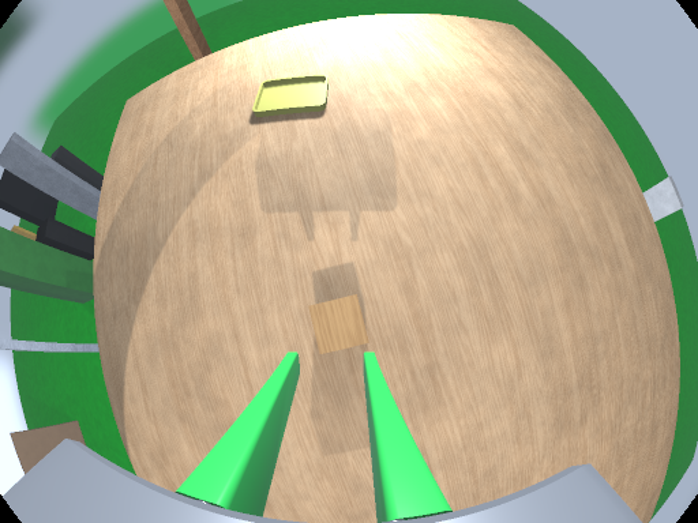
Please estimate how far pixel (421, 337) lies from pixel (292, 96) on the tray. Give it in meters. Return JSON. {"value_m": 0.364}
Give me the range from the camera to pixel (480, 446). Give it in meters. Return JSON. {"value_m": 0.214}
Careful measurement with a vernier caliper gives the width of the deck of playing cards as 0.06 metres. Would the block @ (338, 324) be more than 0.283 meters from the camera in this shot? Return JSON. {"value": false}
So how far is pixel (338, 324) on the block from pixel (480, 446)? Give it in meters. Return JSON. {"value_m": 0.218}
